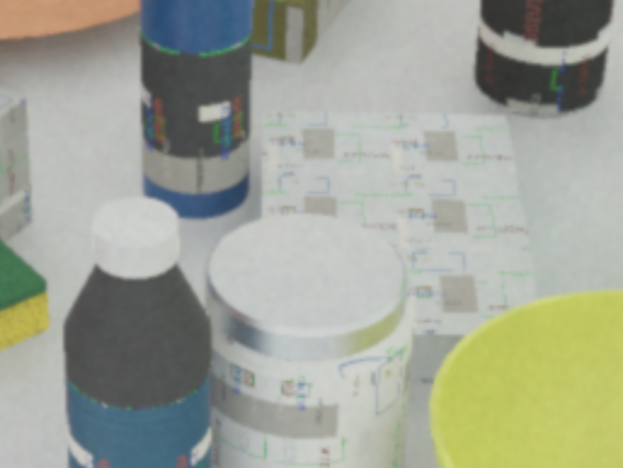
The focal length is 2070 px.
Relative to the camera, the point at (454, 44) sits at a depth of 1.12 m.
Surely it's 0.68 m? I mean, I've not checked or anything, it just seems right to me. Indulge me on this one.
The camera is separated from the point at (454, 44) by 1.12 m.
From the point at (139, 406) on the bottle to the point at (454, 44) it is 0.45 m.
